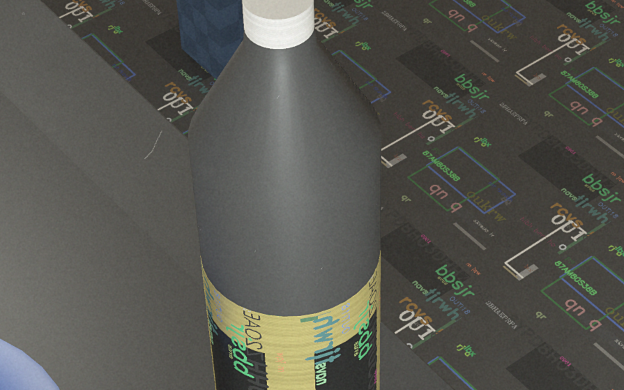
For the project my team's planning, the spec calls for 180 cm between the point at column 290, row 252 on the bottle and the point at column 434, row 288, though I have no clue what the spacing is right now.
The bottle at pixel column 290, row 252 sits 73.6 cm from the camera.
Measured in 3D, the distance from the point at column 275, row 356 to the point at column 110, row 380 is 18.1 cm.
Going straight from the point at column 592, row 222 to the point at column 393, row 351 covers 128.7 cm.
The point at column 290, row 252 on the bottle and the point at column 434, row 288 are 139.7 cm apart.
